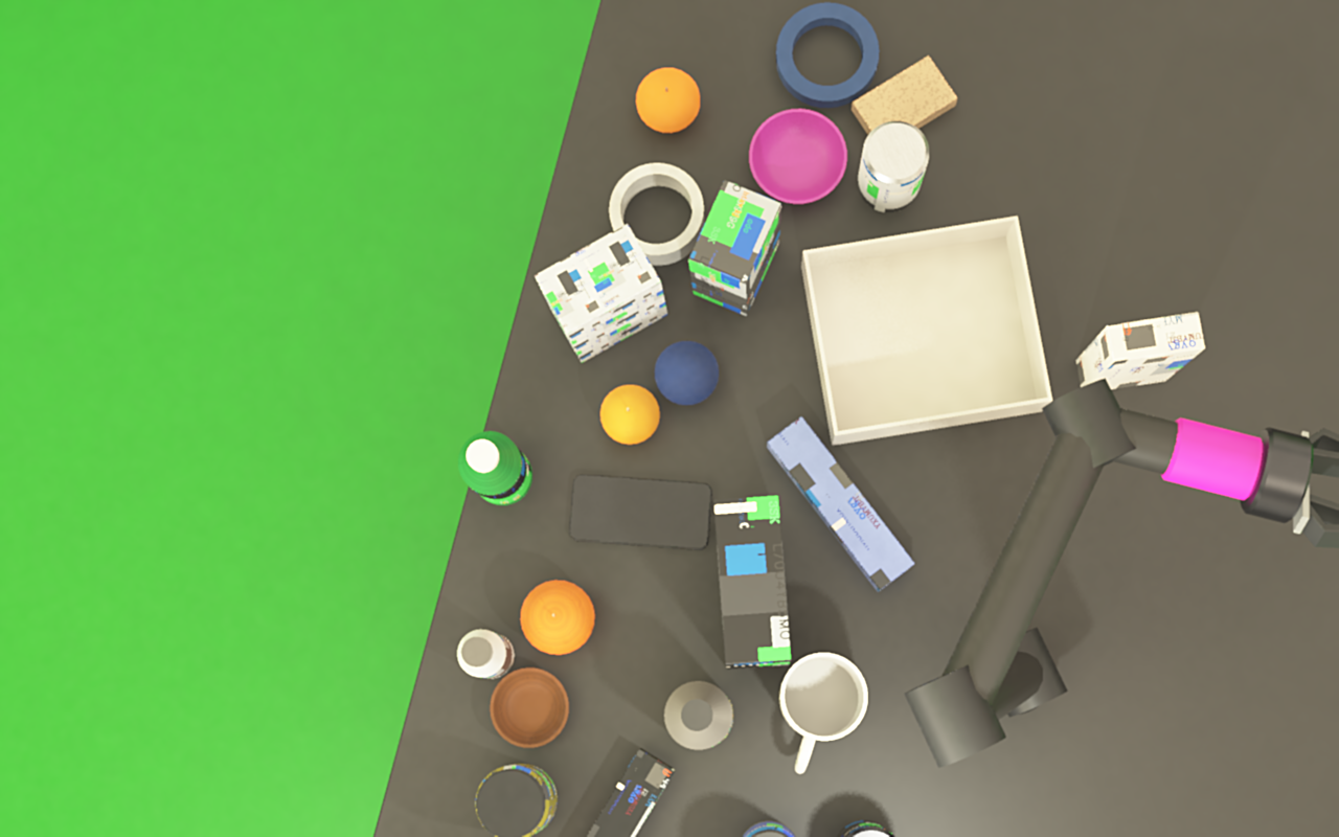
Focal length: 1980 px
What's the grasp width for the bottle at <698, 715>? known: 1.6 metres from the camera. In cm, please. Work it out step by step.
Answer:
Depth: about 160.0 cm, as given
Endpoints: (674, 691), (722, 739)
Apparent size = sqrt((722 - 674)^2 + (739 - 691)^2) = 68 px
Physical size = depth * apparent size / focal length = 160.0 * 68 / 1980 = 5.5 cm
